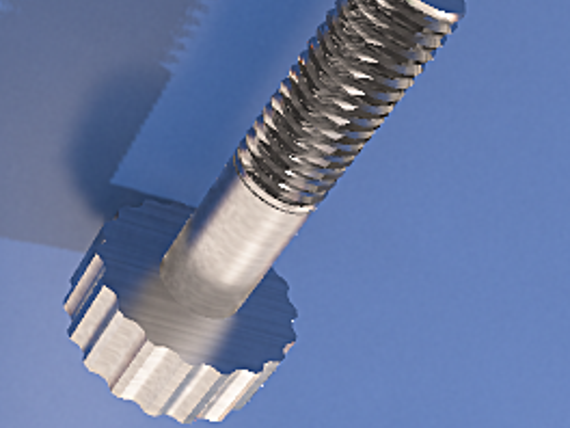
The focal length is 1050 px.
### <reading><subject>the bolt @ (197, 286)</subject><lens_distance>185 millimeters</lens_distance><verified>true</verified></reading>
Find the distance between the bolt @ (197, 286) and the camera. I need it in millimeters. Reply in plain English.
Depth: 185 millimeters.

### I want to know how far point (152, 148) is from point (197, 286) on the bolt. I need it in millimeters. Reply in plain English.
Straight line: 30 millimeters.

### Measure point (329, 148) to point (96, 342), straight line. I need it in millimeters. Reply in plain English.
I get 55 millimeters.

